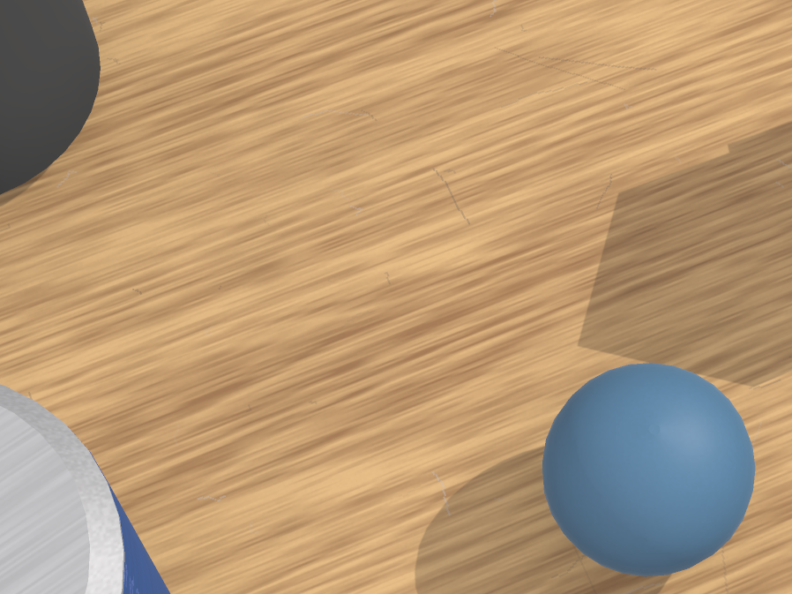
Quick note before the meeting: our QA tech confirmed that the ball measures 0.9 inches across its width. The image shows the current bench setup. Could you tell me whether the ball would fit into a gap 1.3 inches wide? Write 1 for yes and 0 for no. 1
